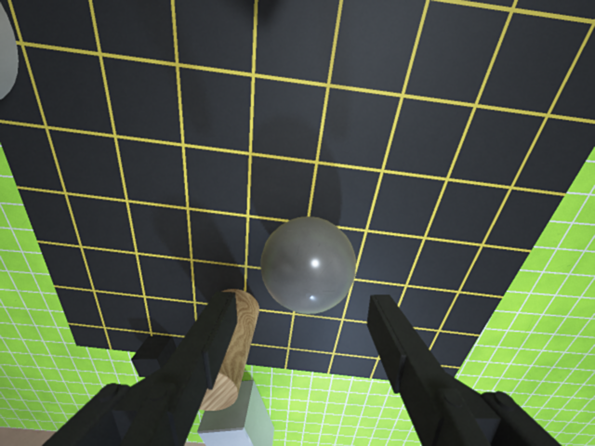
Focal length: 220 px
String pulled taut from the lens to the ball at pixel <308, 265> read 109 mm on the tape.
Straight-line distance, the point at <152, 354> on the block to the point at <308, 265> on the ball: 180 mm.
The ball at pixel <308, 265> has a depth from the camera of 109 mm.
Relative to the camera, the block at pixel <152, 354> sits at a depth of 190 mm.
